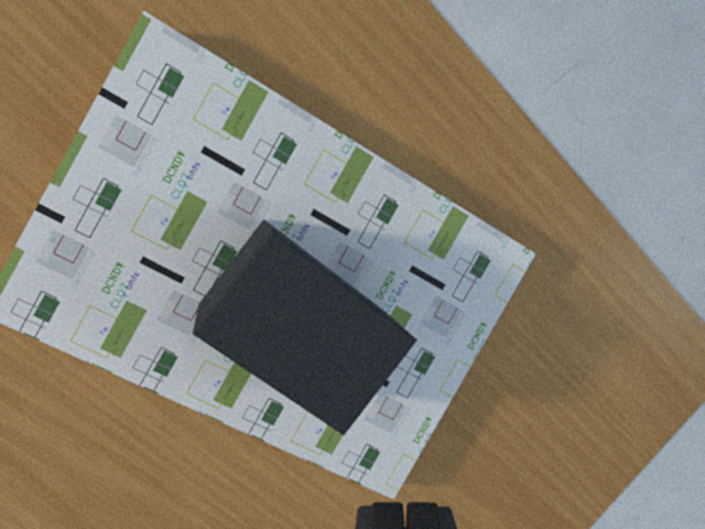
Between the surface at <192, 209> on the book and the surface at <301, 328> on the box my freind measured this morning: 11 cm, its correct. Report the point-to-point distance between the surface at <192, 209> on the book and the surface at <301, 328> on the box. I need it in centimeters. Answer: It's 11 cm, as stated.
